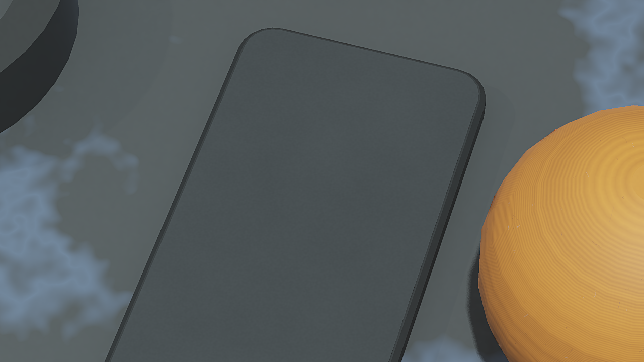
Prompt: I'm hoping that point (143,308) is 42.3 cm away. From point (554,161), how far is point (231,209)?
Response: 10.2 cm

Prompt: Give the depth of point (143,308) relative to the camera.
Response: 54.8 cm

